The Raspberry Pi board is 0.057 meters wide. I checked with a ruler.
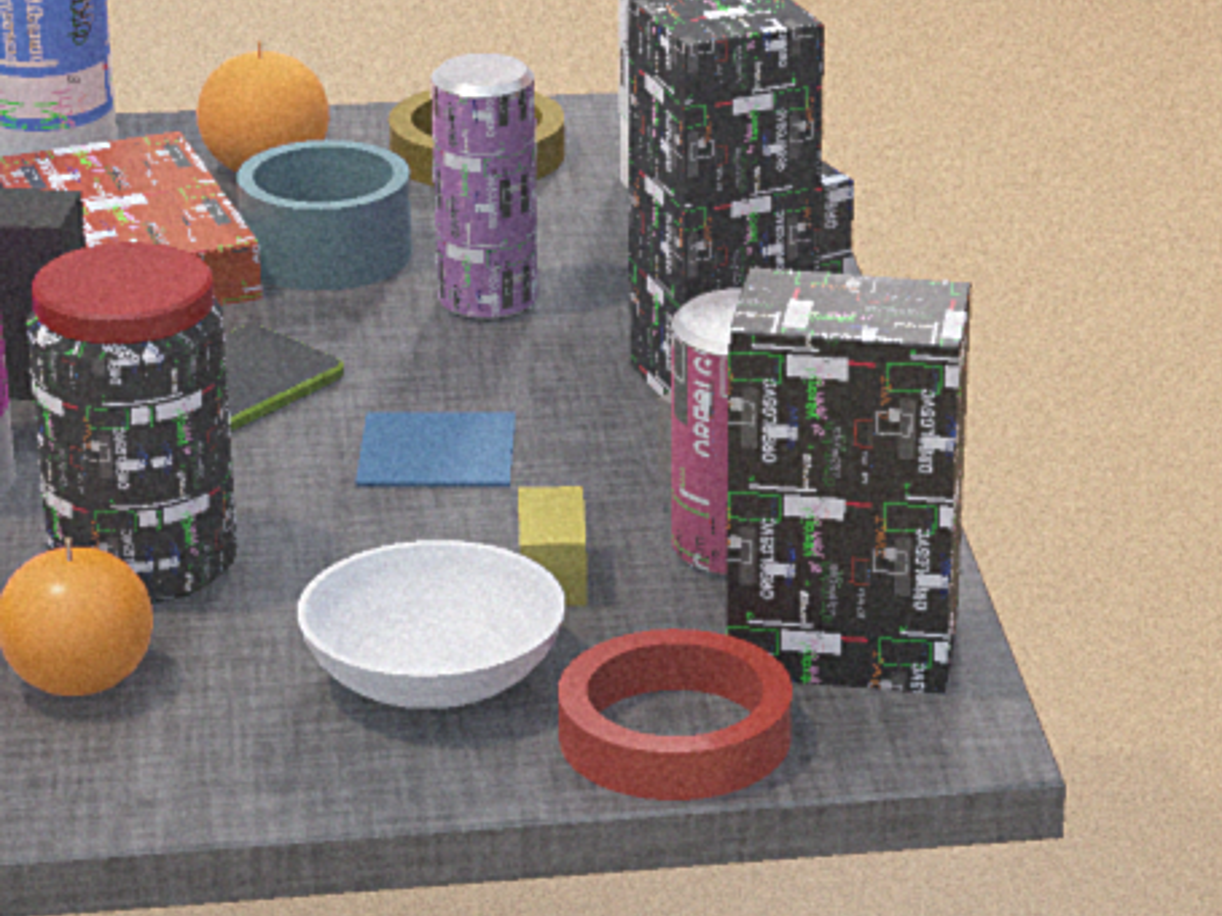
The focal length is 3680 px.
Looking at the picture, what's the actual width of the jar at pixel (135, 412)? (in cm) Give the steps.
Depth ~ 164.9 cm
Opposite edges: (39, 431), (226, 415)
Span in the image = sqrt((226 - 39)**2 + (431 - 415)**2) = 188 px
Real span = depth * span in the image / focal length = 164.9 * 188 / 3680 = 8.4 cm
